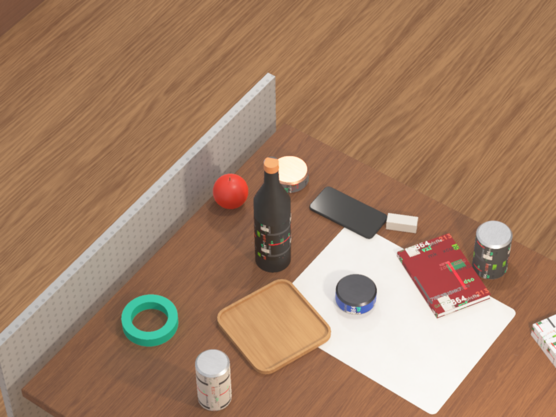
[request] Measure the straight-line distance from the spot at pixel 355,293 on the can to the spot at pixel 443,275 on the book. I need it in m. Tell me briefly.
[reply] Straight line: 0.2 meters.
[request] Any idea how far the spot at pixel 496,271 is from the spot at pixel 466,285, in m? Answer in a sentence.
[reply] The distance is about 0.07 meters.
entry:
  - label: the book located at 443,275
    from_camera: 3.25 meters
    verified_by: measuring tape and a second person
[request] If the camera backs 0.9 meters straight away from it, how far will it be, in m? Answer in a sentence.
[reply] It works out to 4.15 meters.
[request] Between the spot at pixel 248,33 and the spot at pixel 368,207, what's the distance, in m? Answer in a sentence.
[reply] I get 1.45 meters.
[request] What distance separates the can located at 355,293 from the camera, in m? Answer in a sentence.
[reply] The camera is 3.19 meters from the can located at 355,293.
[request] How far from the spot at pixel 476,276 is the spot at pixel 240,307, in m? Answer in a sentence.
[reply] It comes to 0.5 meters.
